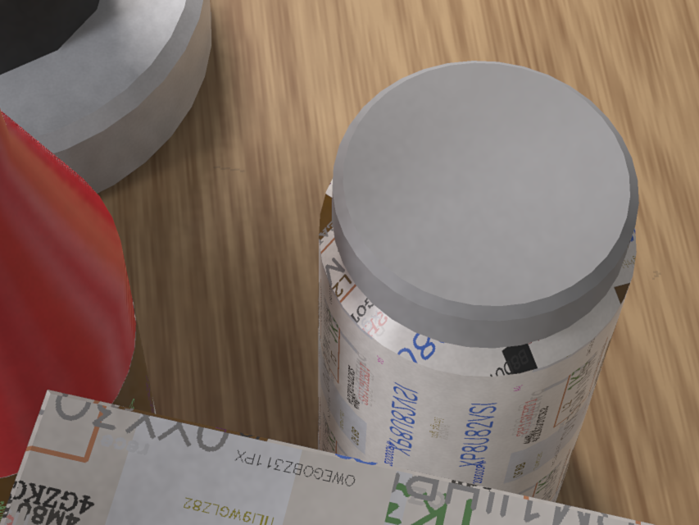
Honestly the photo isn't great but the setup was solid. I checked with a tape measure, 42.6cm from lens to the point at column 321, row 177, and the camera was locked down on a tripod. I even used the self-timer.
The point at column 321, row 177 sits 42.6cm from the camera.
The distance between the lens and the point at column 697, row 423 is 39.4cm.
